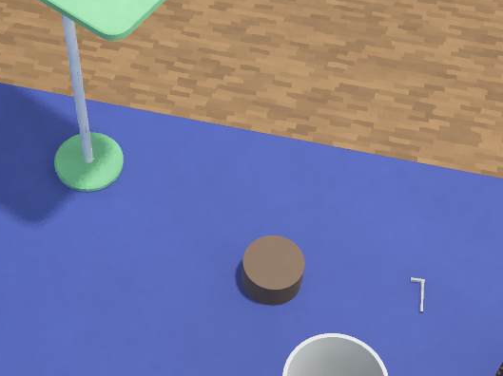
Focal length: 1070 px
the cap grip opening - 50 mm.
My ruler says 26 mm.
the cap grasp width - 26 mm.
